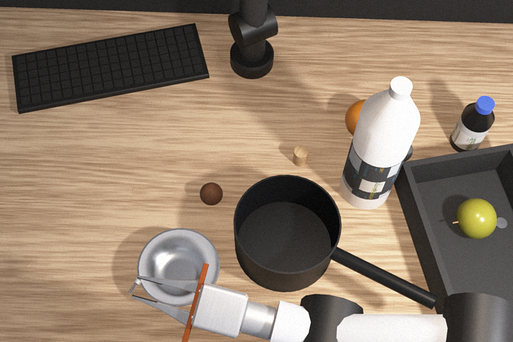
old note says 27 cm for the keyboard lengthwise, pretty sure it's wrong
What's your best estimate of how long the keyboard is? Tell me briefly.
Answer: The true length of the keyboard, not its pixel size, is 35.7 cm.
